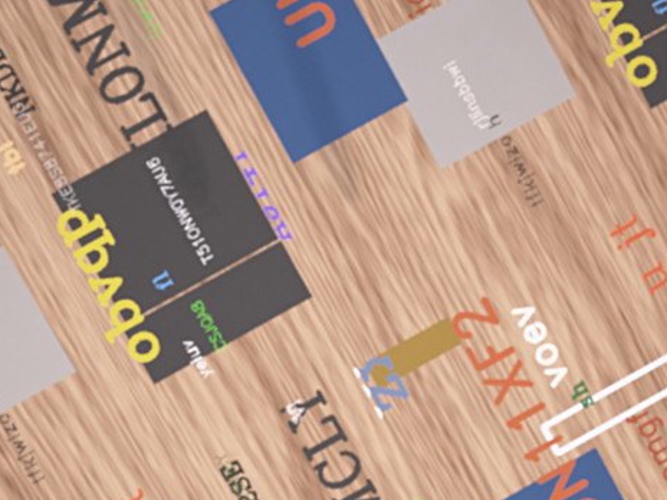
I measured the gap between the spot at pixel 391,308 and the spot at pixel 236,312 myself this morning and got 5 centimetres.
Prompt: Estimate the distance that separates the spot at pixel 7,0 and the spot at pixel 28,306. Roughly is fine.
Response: approx. 10 centimetres

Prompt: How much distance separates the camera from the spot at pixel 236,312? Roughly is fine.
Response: approx. 21 centimetres

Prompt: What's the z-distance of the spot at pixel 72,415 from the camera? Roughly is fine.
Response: approx. 20 centimetres

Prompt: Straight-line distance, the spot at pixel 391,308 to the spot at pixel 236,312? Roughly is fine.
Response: 5 centimetres

